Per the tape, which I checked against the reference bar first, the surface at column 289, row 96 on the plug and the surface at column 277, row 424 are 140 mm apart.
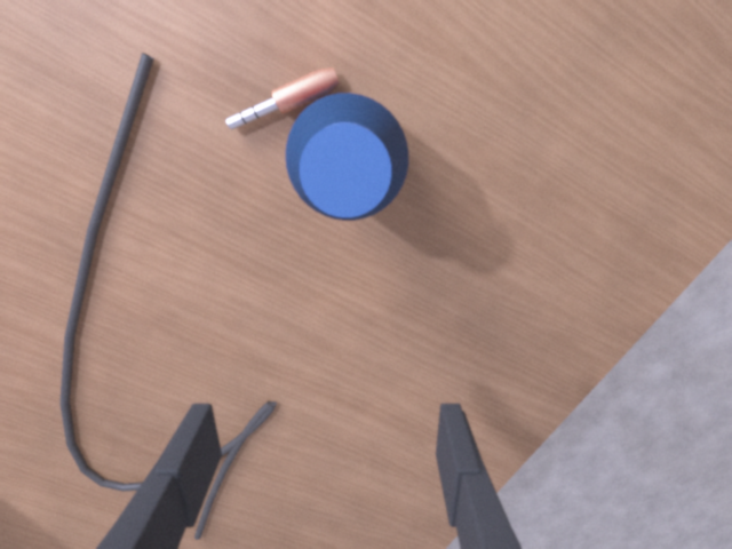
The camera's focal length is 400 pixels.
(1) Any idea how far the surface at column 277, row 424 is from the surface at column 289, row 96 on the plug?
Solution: The vector from the surface at column 289, row 96 on the plug to the surface at column 277, row 424 has a length of 140 mm.
